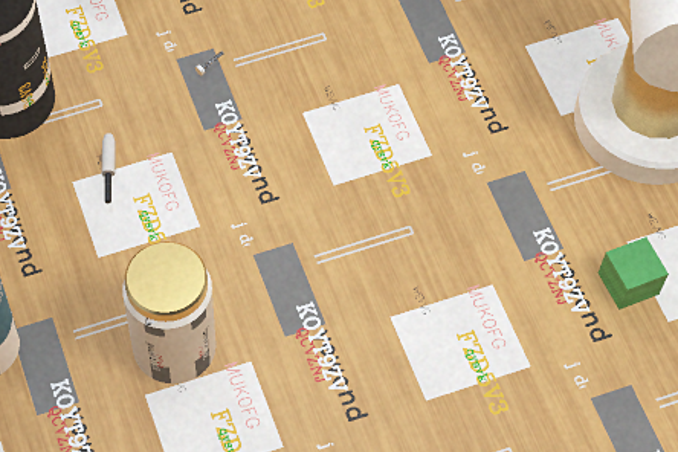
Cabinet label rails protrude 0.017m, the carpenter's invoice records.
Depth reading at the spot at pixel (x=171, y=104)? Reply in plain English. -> 1.52m or so.
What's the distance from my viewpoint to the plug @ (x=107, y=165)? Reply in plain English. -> It's roughly 1.47m from the lens.
